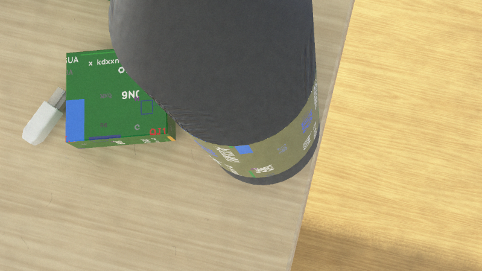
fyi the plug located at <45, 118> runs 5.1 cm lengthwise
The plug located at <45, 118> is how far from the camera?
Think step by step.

Physical span = 5.1 cm (your figure)
Edges: (28, 141), (65, 91)
Span in pixels = √((65 - 28)² + (141 - 91)²) = 62 px
Focal length ≈ 640 px
Distance = focal length × physical span / span in pixels = 640 × 5.1 / 62 = 52.6 cm
